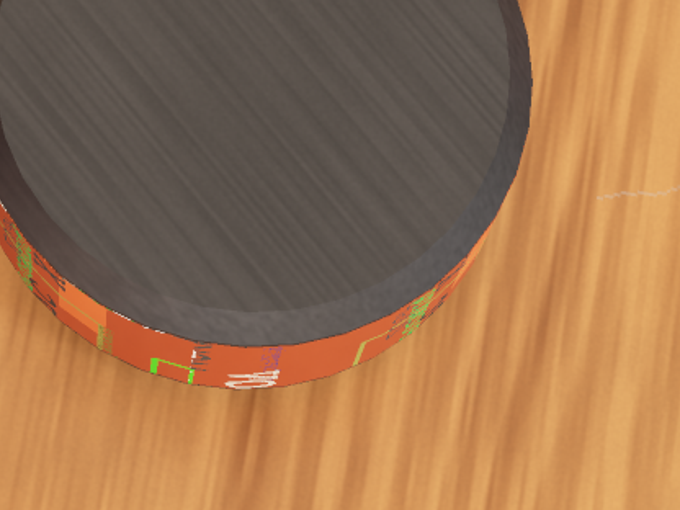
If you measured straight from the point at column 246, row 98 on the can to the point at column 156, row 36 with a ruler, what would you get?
Straight line: 0.016 m.
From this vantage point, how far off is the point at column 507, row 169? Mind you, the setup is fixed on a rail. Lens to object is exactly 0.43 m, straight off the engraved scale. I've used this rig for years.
0.43 m from the camera.
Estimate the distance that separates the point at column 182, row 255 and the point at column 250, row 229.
I get 0.011 m.
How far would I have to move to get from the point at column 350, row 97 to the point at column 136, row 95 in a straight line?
I get 0.032 m.
